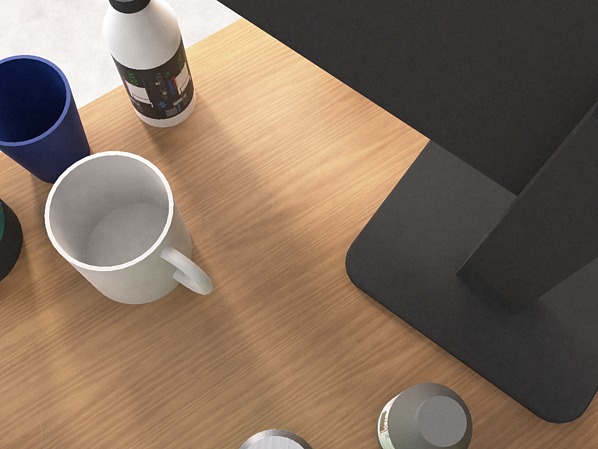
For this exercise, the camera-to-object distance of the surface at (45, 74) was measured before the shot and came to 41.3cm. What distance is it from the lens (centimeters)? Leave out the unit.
41.3
